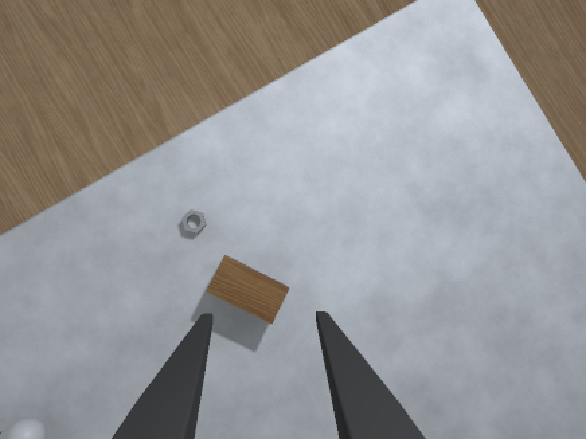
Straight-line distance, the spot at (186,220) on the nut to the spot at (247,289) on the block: 8.6 cm.
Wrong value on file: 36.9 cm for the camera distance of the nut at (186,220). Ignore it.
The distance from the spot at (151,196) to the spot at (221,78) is 104.8 cm.
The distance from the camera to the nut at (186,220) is 39.2 cm.
